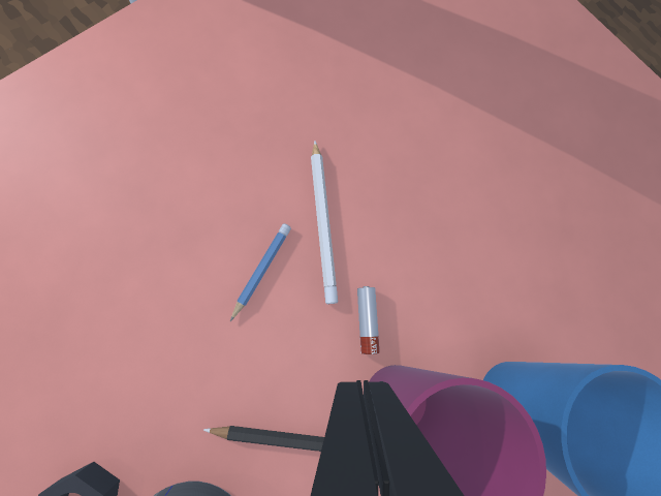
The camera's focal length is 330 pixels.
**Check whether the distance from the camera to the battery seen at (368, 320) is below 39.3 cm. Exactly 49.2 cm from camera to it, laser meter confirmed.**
no

